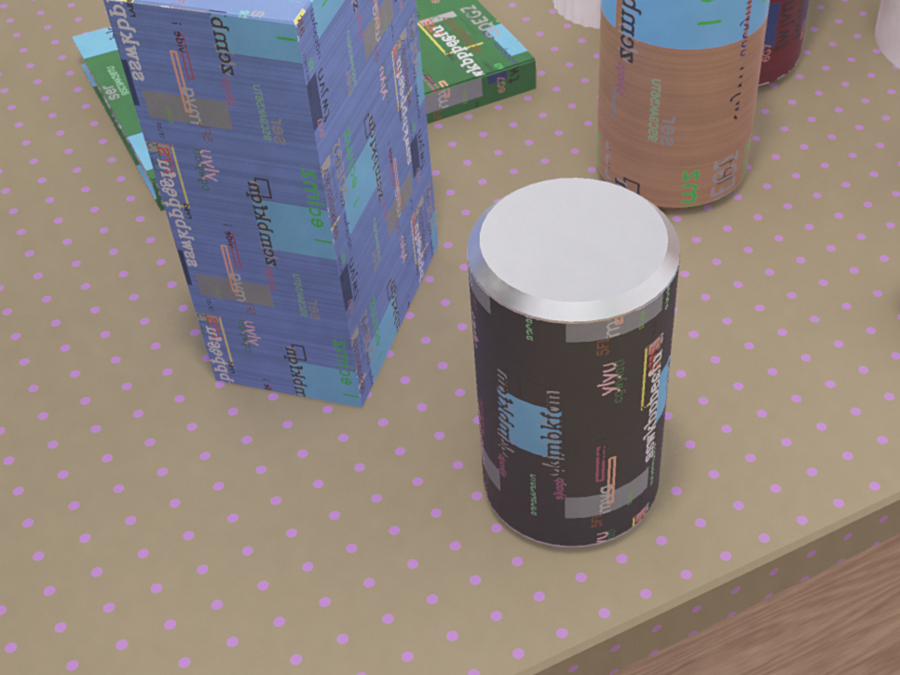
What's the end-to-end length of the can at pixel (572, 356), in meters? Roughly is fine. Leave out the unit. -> 0.13
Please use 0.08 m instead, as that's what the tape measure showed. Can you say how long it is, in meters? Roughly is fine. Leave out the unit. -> 0.08
